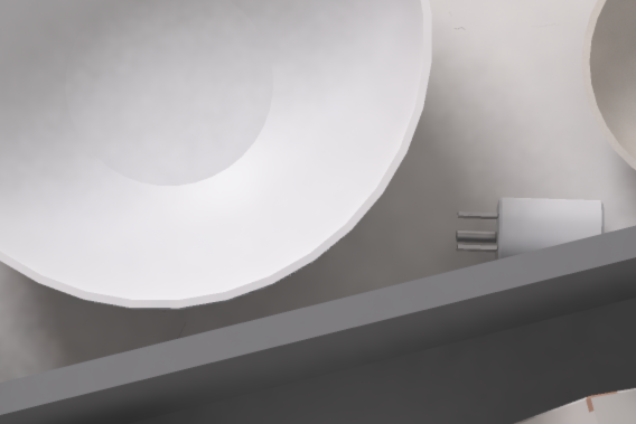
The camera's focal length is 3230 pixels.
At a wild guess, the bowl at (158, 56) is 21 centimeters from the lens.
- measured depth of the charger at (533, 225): 122 centimeters
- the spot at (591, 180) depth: 125.6 centimeters
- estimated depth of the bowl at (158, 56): 126.1 centimeters
